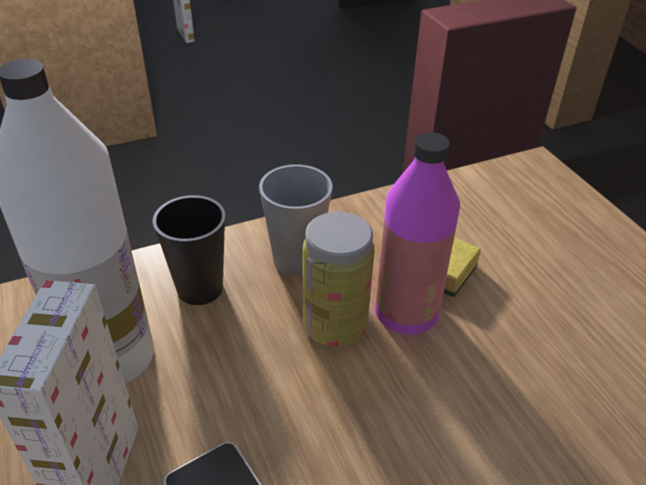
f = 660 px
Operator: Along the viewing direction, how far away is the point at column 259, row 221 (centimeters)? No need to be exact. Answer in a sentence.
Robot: Along the camera's viewing axis, the point at column 259, row 221 is 83cm out.
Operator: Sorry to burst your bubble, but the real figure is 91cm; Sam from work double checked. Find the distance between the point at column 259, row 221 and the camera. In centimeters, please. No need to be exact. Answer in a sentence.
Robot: The camera sees the point at column 259, row 221 at a depth of 91cm.
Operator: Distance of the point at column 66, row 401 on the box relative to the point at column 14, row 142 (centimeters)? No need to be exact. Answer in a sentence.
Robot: The direct distance between the point at column 66, row 401 on the box and the point at column 14, row 142 works out to 21cm.
